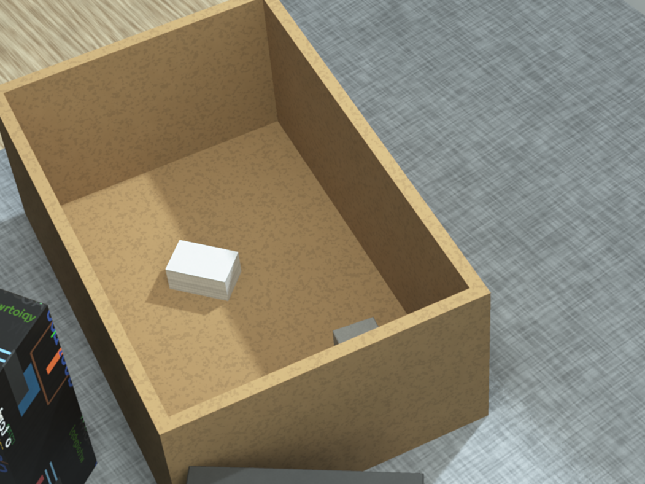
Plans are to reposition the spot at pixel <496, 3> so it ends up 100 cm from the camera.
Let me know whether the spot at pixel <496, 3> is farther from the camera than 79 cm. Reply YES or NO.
YES
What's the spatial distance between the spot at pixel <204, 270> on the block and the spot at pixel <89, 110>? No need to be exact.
13 cm
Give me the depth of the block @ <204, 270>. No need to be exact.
105 cm
